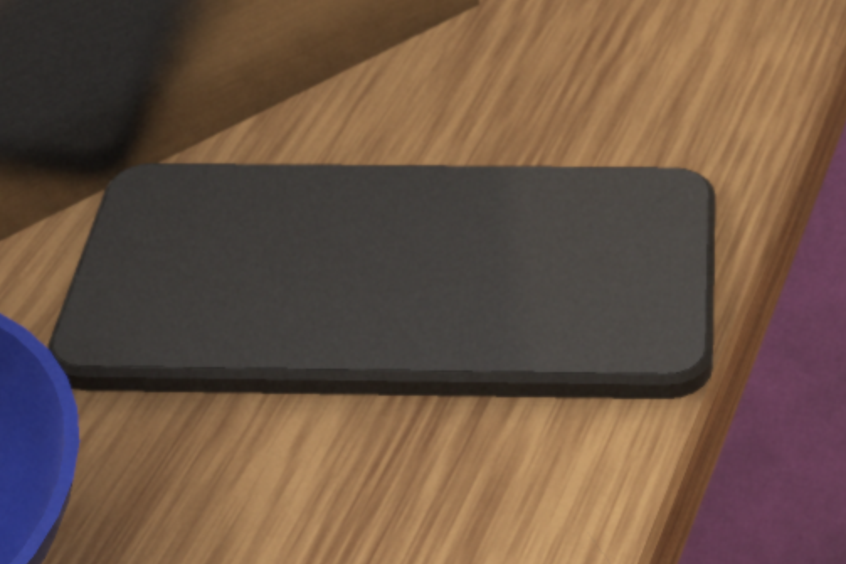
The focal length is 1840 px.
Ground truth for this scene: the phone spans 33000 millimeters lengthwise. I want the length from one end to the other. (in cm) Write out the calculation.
33000 millimeters can't be right, so I'll go by the picture.
Distance ≈ 45.0 cm
Edges: (73, 277), (714, 283)
Apparent span = √((714 - 73)² + (283 - 277)²) = 641 px
Physical span = distance × apparent span / focal length = 45.0 × 641 / 1840 = 15.7 cm
